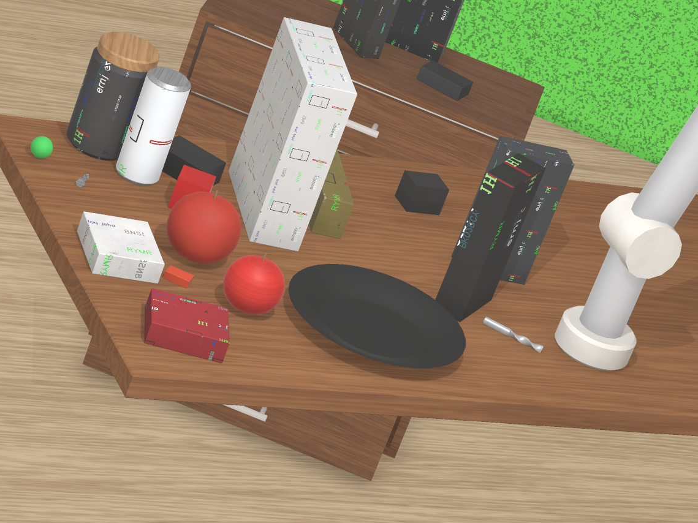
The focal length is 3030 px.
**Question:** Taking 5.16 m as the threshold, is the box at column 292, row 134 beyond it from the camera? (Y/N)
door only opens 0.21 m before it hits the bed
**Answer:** N.

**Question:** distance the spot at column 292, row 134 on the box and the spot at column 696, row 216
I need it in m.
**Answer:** 0.77 m.

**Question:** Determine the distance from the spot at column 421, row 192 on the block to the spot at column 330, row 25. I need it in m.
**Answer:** 1.21 m.

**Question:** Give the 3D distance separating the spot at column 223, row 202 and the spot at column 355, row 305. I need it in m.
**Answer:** 0.2 m.

